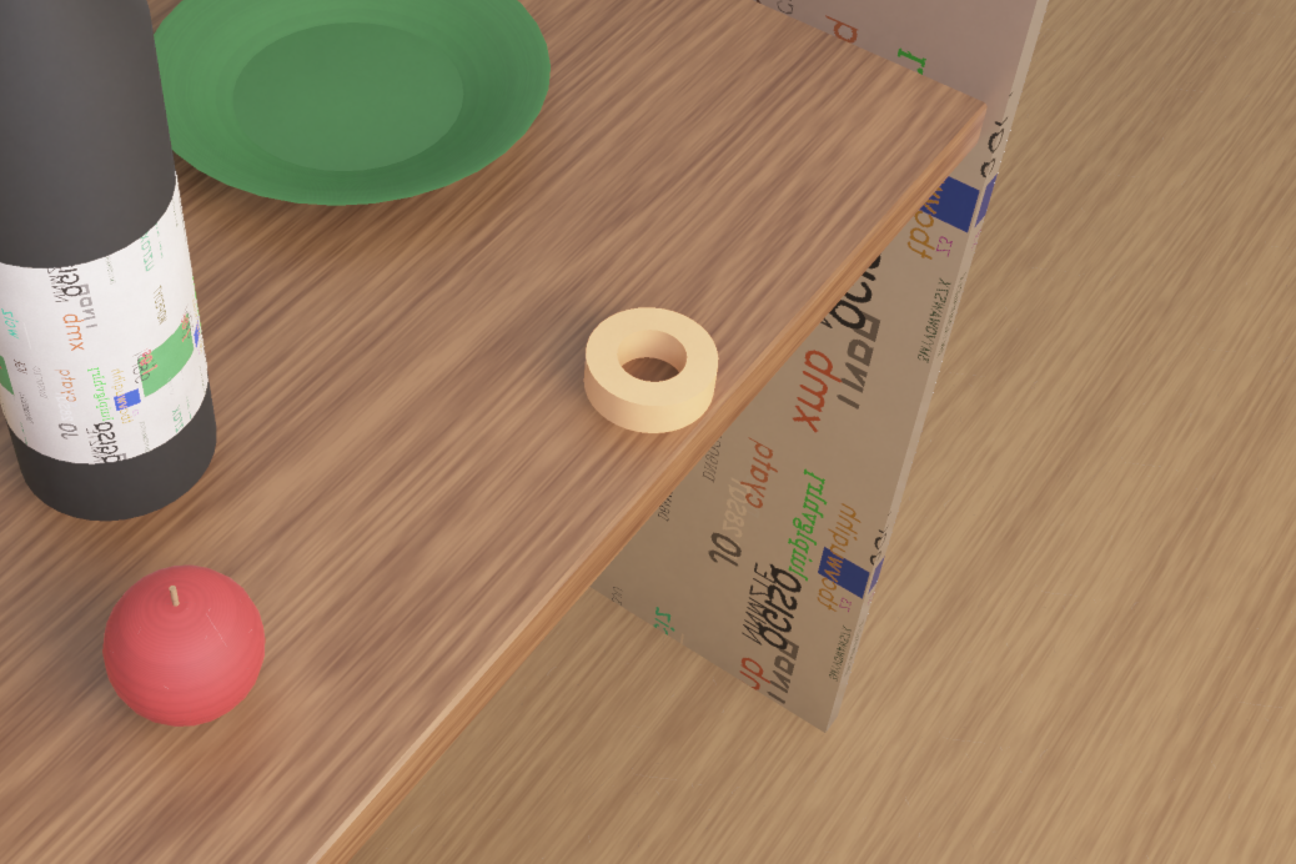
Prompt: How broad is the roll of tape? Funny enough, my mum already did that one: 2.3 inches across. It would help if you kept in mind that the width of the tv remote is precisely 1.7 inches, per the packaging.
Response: 2.3 inches

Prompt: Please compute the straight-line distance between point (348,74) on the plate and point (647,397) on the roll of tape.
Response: approx. 11.2 inches

